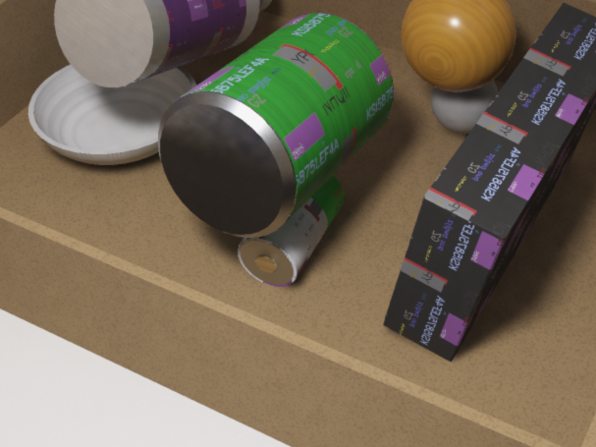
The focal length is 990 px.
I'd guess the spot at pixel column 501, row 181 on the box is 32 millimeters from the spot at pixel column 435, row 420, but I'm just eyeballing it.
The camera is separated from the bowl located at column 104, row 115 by 610 millimeters.
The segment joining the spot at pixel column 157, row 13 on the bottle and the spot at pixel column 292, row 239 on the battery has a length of 135 millimeters.
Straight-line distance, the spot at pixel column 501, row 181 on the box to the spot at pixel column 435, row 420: 109 millimeters.
